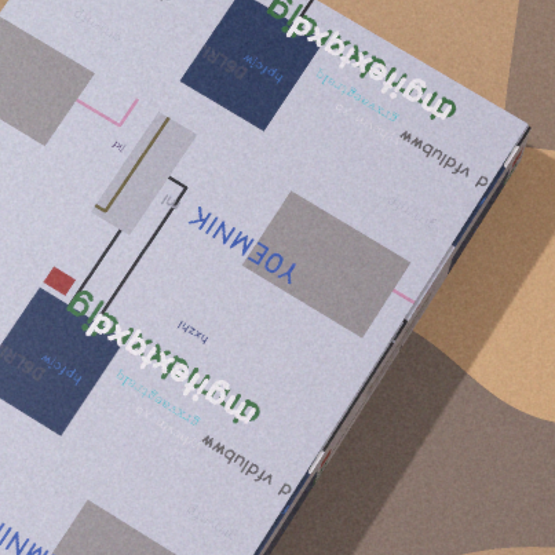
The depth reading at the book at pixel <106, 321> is 67.1 cm.
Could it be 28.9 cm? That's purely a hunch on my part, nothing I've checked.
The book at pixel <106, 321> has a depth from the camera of 67.1 cm.
